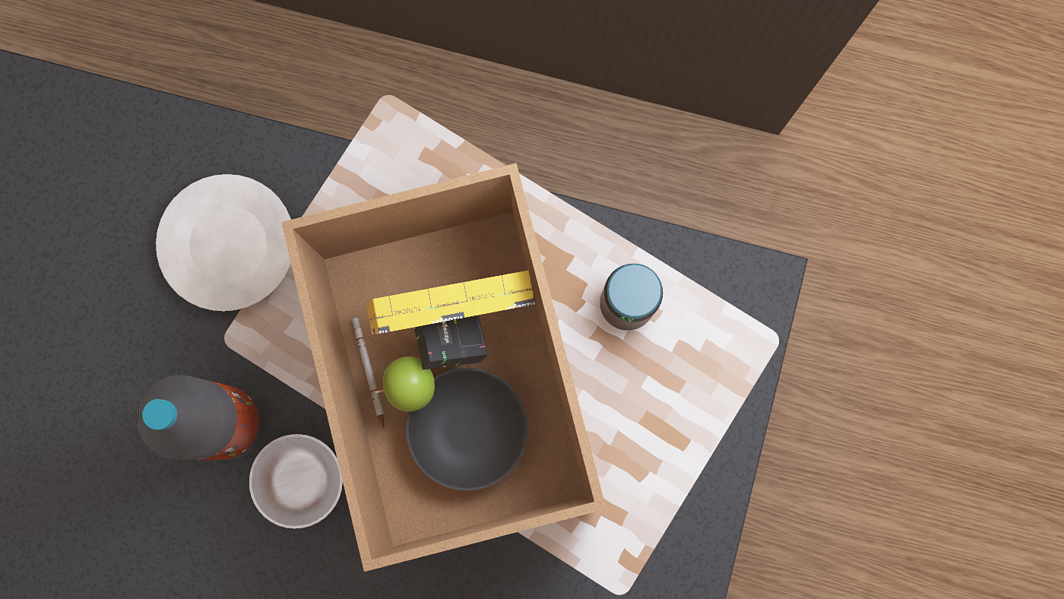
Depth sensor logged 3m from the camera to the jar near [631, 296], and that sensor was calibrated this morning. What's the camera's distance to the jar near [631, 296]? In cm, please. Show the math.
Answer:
Distance ≈ 300.0 cm, as given
Answer: 300.0 cm
